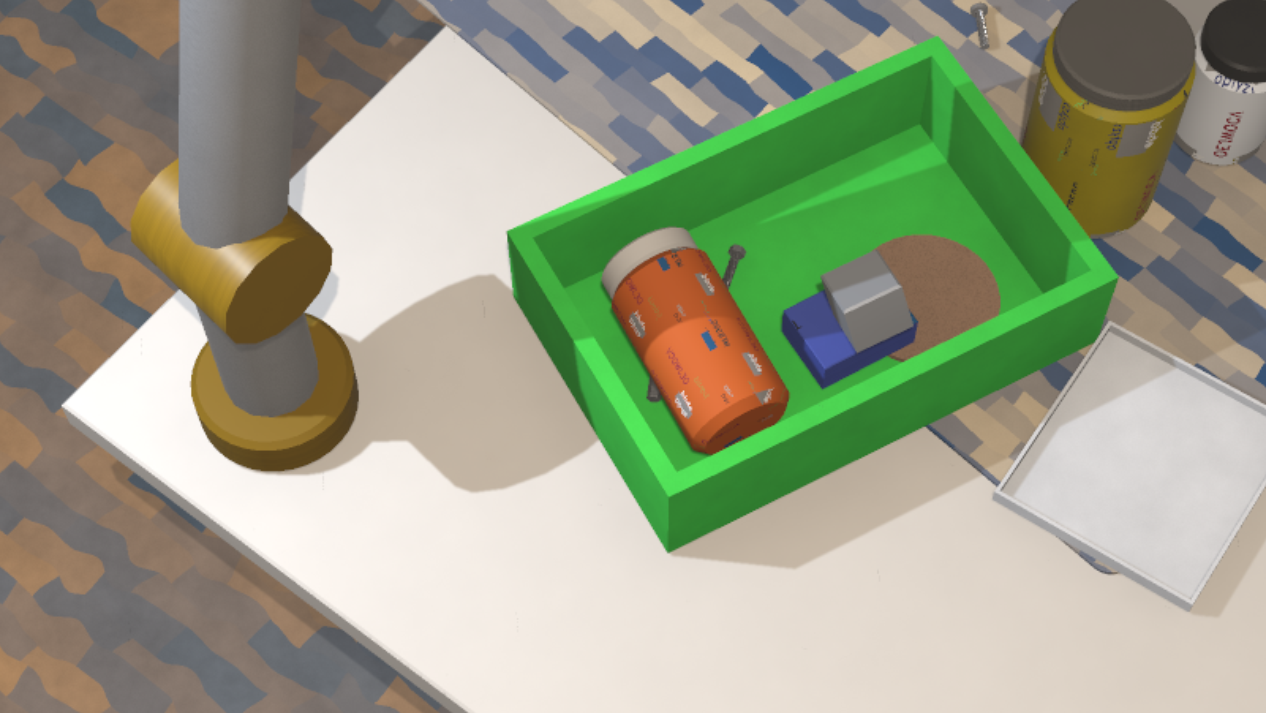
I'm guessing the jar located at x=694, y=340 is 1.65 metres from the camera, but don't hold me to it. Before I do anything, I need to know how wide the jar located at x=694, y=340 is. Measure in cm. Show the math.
Distance from the camera ≈ 133.7 cm
Edges: (645, 366), (740, 311)
Apparent size = sqrt((740 - 645)^2 + (366 - 311)^2) = 110 px
Focal length ≈ 2280 px
Actual size = distance from the camera * apparent size / focal length = 133.7 * 110 / 2280 = 6.5 cm
